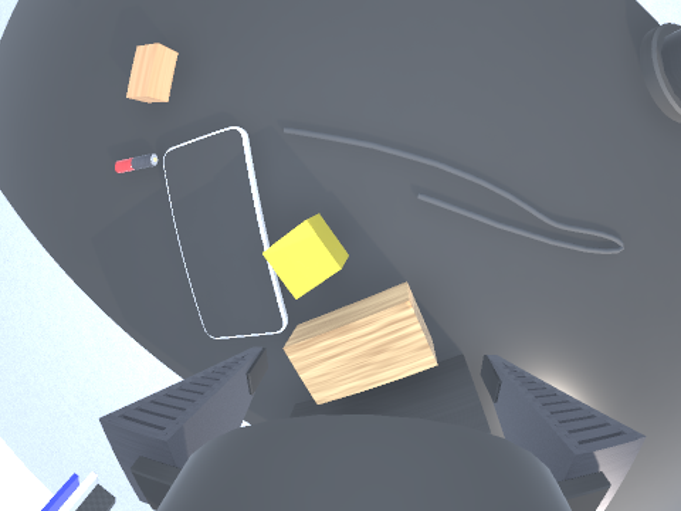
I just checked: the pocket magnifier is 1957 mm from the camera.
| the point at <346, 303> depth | 251 mm |
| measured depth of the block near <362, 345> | 215 mm |
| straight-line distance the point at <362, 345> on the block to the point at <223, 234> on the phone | 128 mm |
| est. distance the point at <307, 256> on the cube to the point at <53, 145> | 321 mm |
